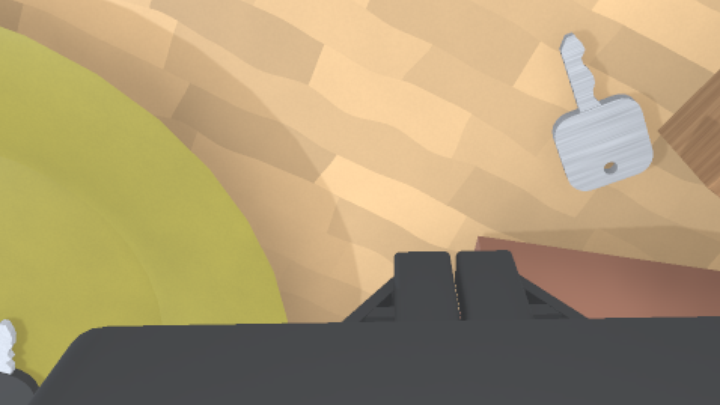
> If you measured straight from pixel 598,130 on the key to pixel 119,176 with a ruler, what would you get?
0.137m.
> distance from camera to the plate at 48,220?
0.207m.
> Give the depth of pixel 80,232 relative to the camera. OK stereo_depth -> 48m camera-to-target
I think there's been a mix-up: it looks like 0.208m, not 48m.
